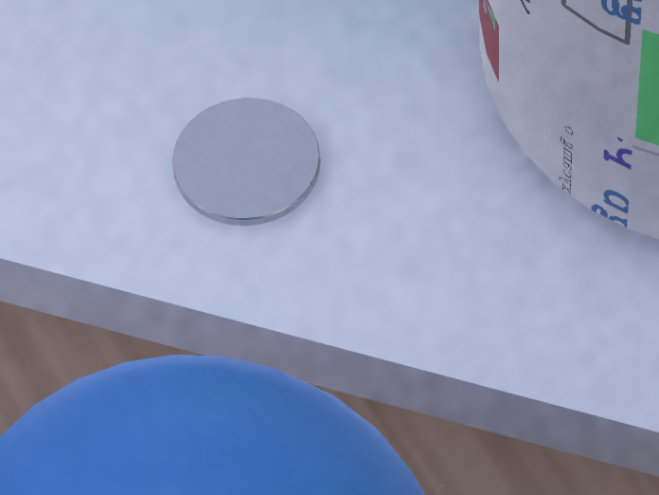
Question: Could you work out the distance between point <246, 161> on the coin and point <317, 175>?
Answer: 1.1cm

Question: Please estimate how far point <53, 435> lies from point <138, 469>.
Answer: 1.6cm

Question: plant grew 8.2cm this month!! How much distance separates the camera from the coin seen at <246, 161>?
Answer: 49.4cm

